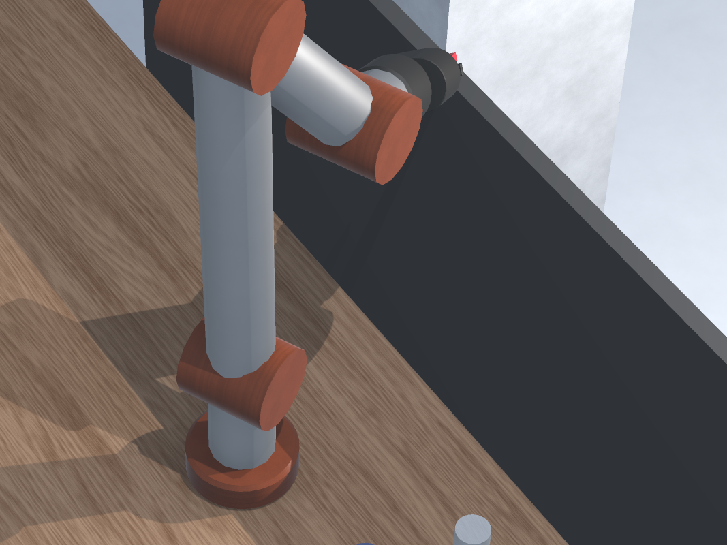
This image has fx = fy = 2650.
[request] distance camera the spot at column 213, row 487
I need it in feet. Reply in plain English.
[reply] Close to 8ft.
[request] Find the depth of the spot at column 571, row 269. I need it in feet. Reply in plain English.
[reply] Around 8.3ft.
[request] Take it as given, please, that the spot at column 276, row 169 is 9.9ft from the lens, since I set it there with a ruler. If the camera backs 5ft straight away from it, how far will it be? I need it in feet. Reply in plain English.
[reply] It works out to 14.9ft.
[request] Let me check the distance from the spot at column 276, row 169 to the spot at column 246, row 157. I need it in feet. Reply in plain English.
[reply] I get 2.9ft.
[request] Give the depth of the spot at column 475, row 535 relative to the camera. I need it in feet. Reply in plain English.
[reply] The depth is 7.1ft.
